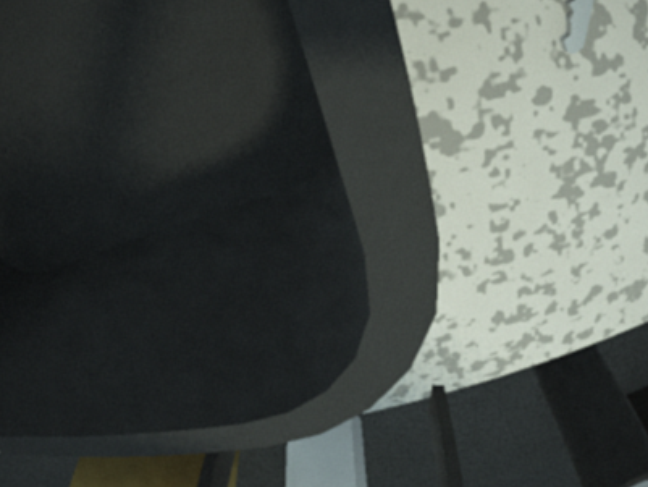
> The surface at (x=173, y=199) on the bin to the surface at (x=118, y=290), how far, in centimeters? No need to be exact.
3 cm
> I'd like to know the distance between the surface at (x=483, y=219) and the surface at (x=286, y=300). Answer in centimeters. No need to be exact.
8 cm
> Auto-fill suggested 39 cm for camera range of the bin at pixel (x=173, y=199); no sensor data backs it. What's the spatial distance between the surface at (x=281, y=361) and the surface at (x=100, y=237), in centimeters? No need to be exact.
10 cm
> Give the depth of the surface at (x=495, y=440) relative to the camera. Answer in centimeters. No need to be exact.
165 cm
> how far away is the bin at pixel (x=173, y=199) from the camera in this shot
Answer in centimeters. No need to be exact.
12 cm
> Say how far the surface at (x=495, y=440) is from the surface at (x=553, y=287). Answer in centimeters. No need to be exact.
191 cm
